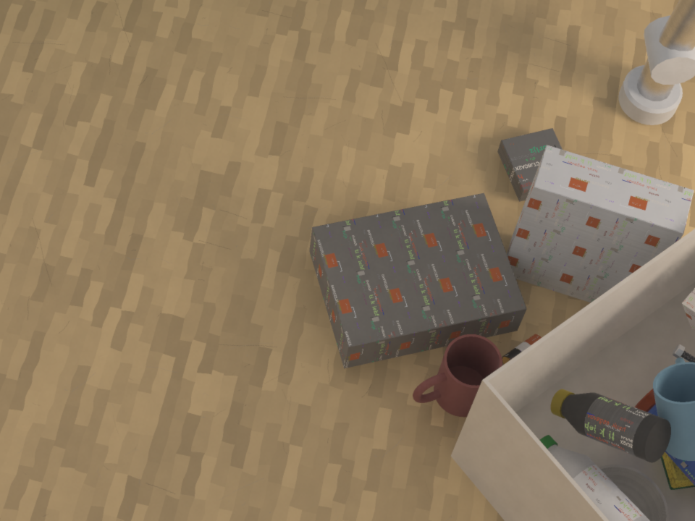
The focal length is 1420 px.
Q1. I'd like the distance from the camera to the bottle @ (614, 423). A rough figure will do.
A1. Roughly 5 ft

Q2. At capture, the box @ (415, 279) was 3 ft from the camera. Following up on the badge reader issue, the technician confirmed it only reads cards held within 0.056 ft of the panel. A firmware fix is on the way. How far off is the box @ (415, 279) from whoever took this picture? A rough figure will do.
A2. 3 ft

